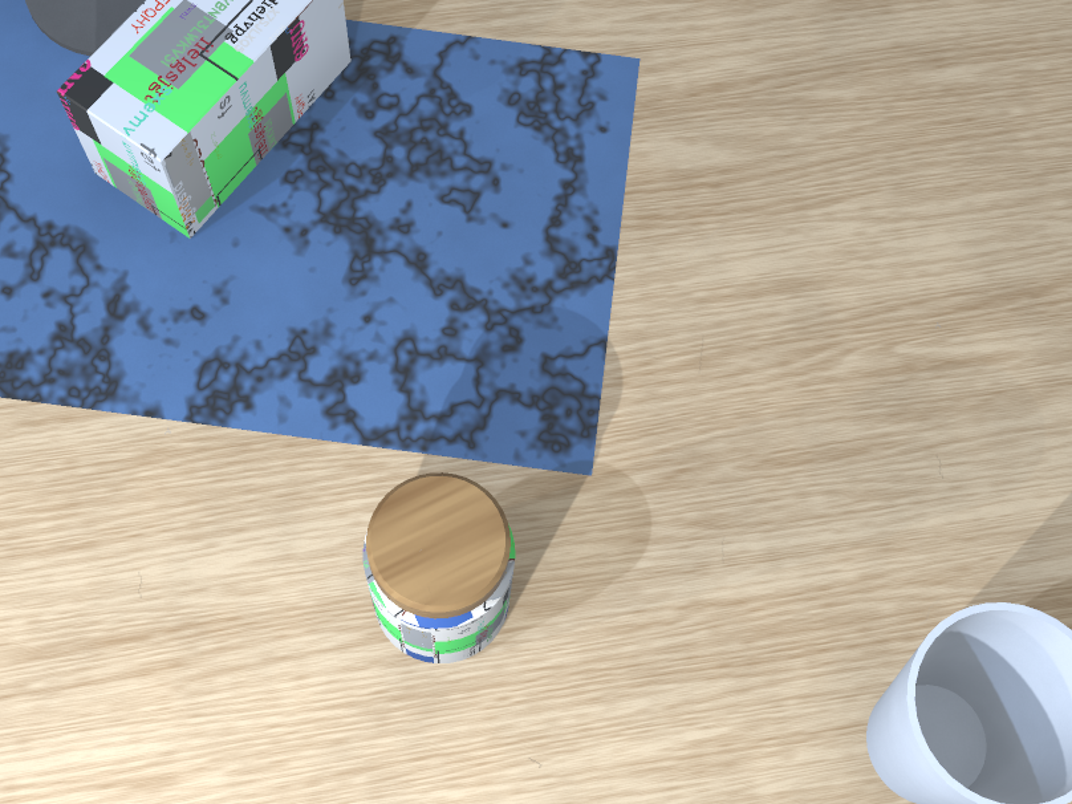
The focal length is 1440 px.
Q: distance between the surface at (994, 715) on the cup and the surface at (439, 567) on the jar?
roughly 10 inches
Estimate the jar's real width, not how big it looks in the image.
roughly 2.2 inches
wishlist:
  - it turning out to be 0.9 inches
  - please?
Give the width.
roughly 2.2 inches
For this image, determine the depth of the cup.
roughly 24.4 inches
